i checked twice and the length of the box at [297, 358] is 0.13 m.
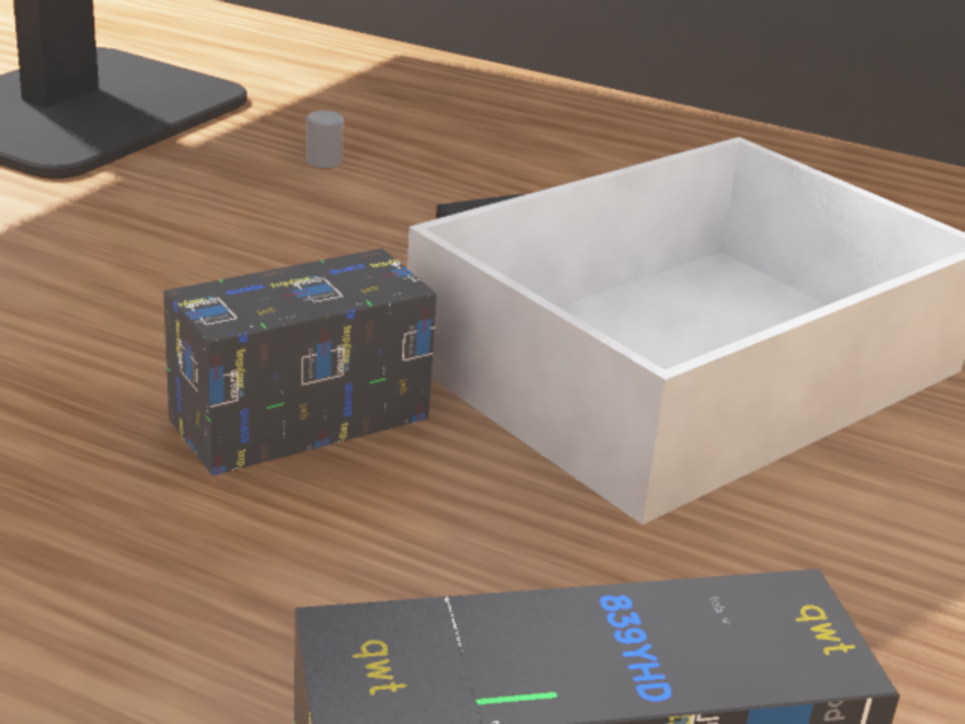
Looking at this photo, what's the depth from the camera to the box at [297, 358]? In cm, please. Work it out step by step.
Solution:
Actual span ≈ 13.0 cm (your figure)
Opposite edges: (167, 386), (434, 335)
Span in pixels = √((434 − 167)² + (386 − 335)²) = 272 px
Focal length ≈ 1440 px
Distance = focal length × actual span / span in pixels = 1440 × 13.0 / 272 = 68.8 cm
